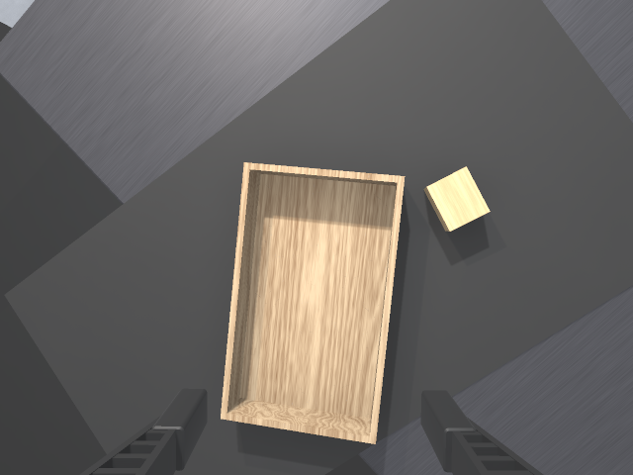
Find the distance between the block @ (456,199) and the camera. 32.4 cm
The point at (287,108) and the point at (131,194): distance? 14.7 cm
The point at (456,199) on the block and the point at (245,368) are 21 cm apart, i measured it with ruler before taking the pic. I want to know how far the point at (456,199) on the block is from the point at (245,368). 21 cm
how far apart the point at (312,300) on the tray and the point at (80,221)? 116.1 cm
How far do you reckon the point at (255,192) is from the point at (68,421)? 131.3 cm
